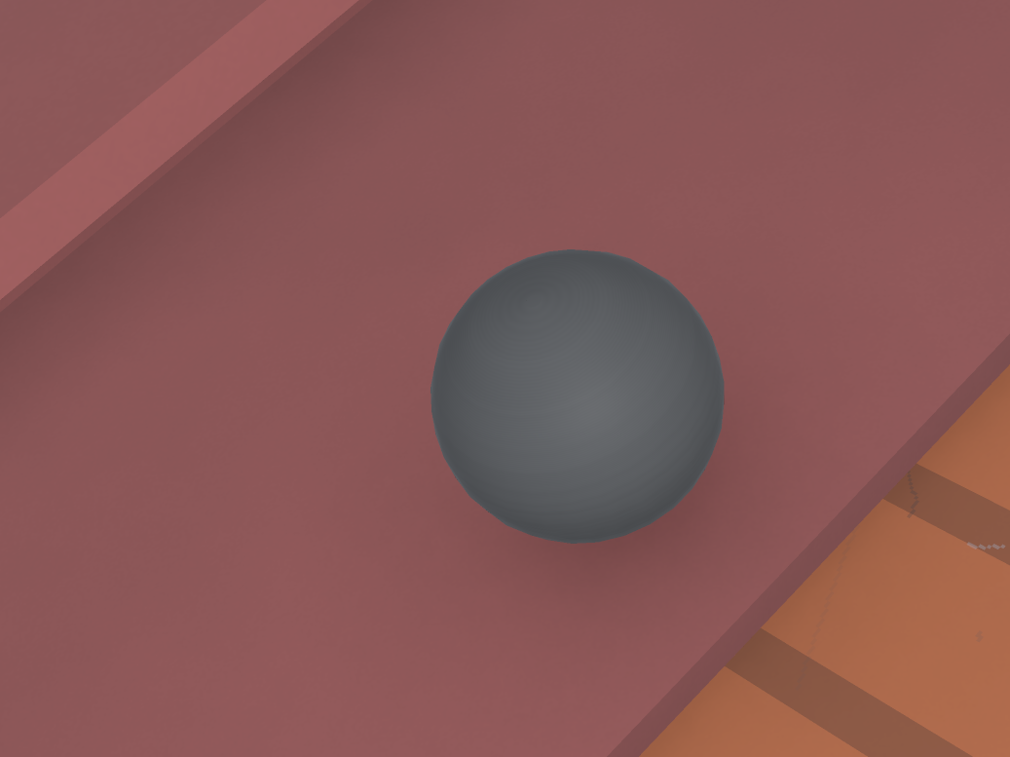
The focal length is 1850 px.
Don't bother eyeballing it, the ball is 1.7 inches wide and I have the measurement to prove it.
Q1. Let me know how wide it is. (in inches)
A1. 1.7

